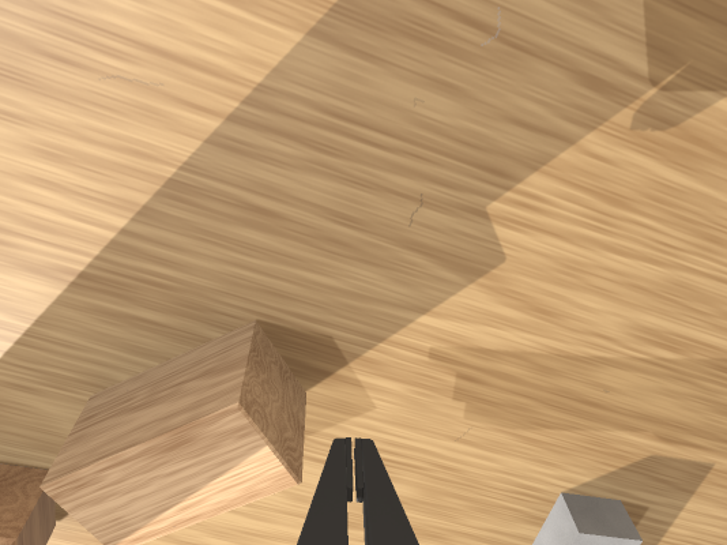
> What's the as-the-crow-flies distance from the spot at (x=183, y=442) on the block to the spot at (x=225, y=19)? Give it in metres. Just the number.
0.135
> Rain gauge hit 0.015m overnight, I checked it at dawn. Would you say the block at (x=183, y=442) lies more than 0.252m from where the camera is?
nope
